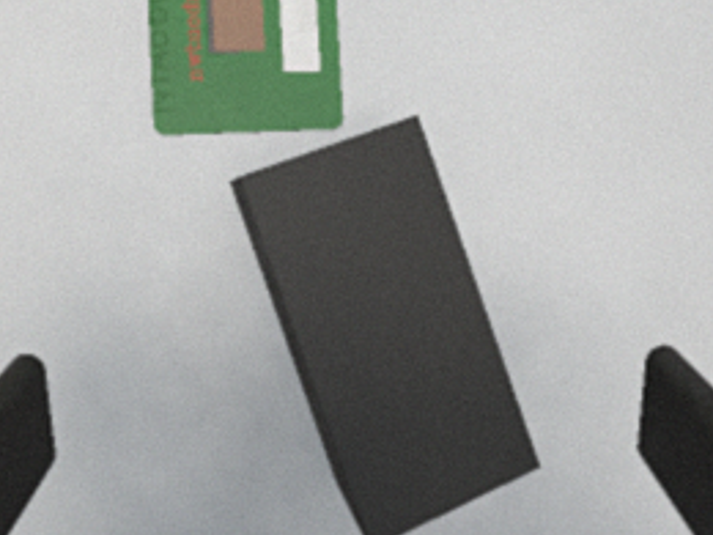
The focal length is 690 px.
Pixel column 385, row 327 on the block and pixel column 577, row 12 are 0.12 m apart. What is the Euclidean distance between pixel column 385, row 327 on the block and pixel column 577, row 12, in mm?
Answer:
120 millimetres
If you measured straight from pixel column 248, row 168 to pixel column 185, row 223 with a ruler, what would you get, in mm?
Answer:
23 millimetres
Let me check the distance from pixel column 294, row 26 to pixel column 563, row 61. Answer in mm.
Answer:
84 millimetres
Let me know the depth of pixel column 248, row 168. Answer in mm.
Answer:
188 millimetres
